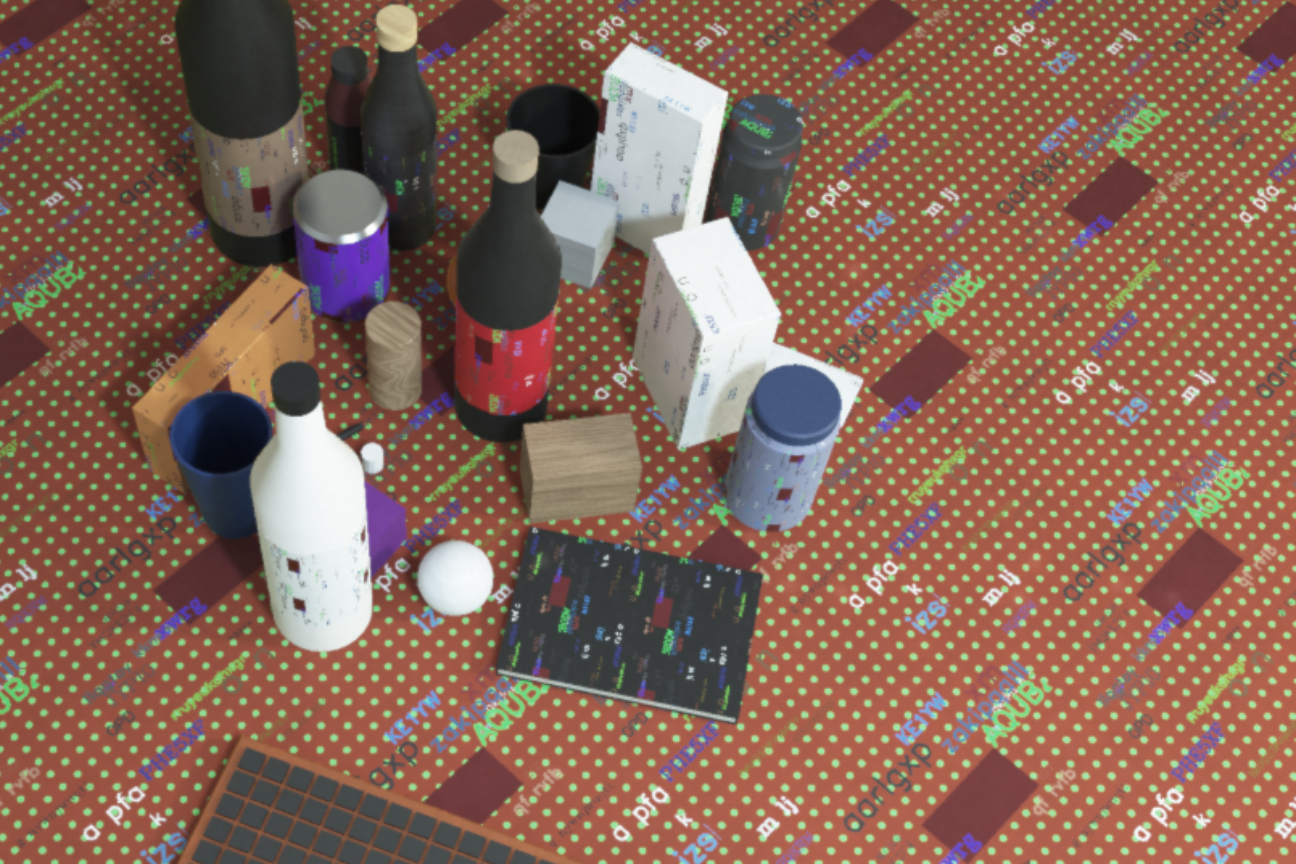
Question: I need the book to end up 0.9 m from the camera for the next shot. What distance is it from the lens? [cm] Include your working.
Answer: Actual size ~ 18.2 cm
Edges: (513, 600), (749, 649)
Size in pixels = sqrt((749 - 513)**2 + (649 - 600)**2) = 241 px
Focal length ~ 1790 px
Depth = focal length * actual size / size in pixels = 1790 * 18.2 / 241 = 135.2 cm
